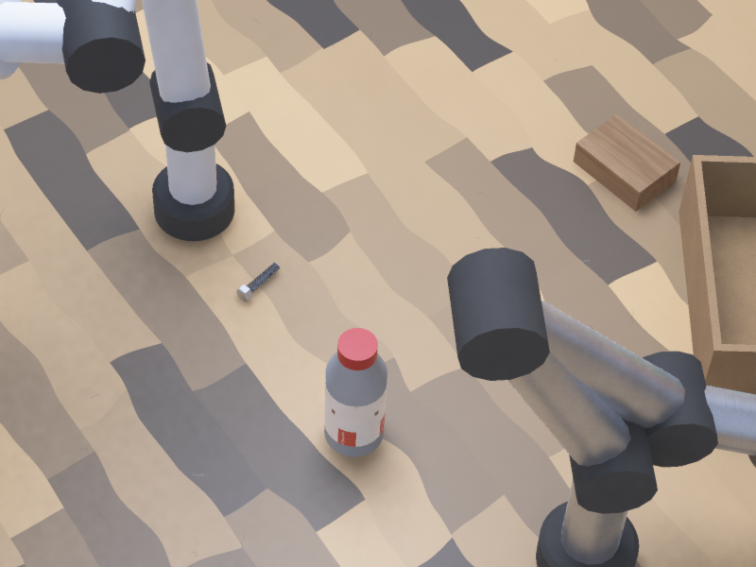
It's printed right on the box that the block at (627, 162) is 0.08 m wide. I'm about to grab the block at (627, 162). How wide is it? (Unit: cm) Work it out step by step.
True span ~ 8.0 cm (as stated)
So the width is 8.0 cm.
